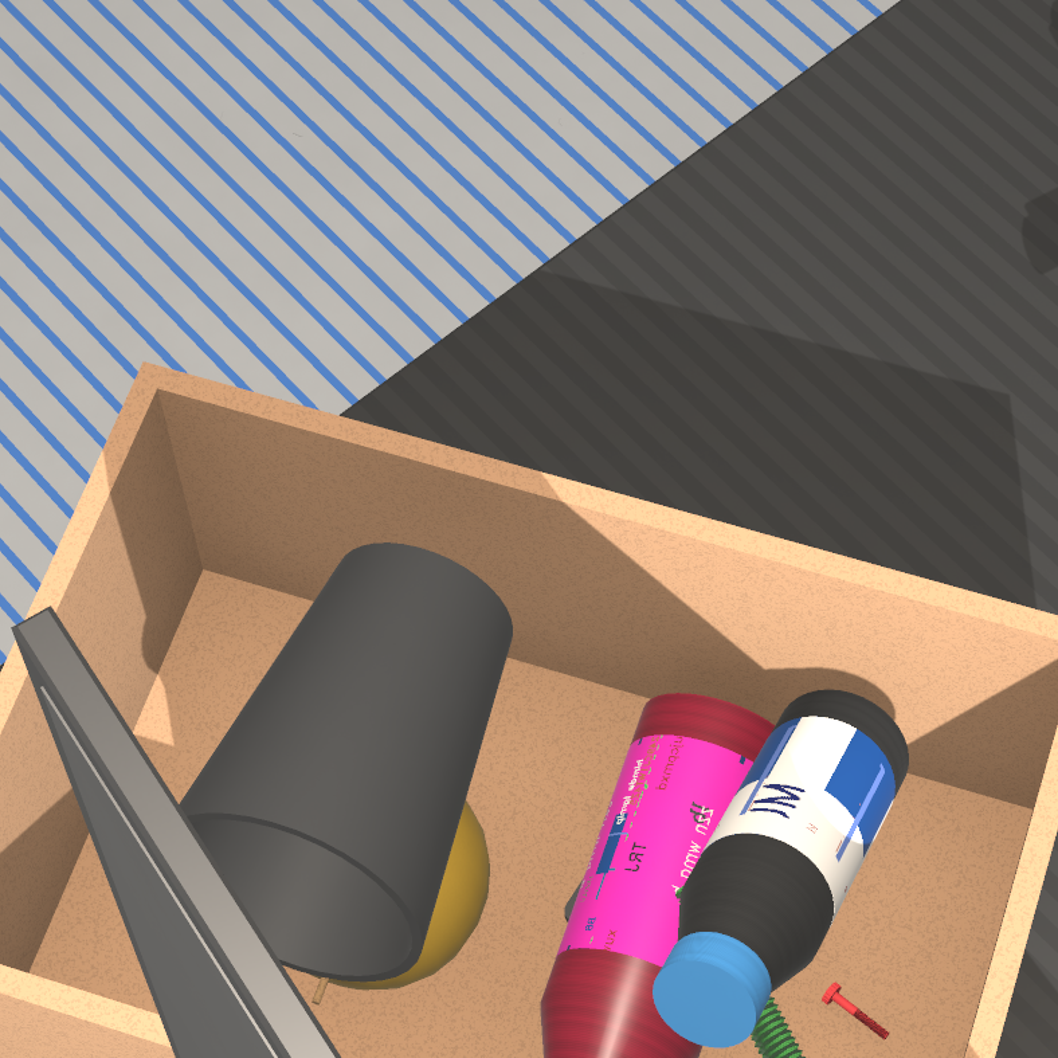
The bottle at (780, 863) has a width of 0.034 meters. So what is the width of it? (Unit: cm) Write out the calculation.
Real size ≈ 3.4 cm (given)
There's nothing to calculate: the width is 3.4 cm.
